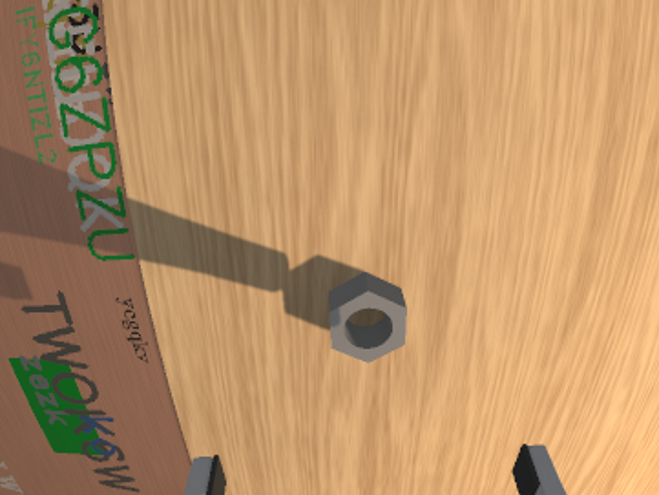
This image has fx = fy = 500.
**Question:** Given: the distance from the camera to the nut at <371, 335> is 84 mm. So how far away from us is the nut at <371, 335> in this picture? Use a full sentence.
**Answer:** Along the camera's viewing axis, the nut at <371, 335> is 84 mm out.

